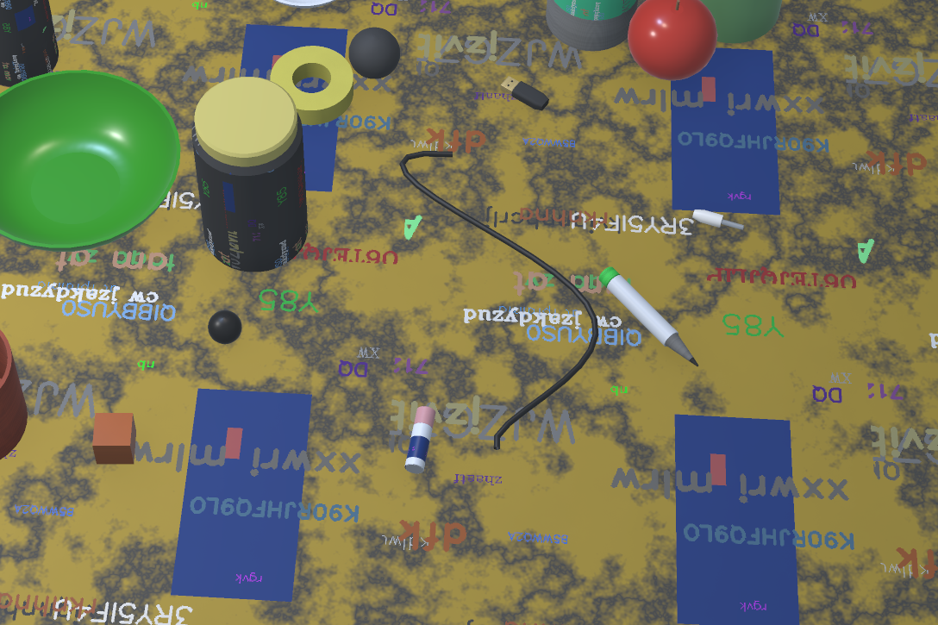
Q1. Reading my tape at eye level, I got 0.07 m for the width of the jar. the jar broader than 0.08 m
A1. No.

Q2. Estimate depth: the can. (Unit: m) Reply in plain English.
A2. It's 1.5 m away.

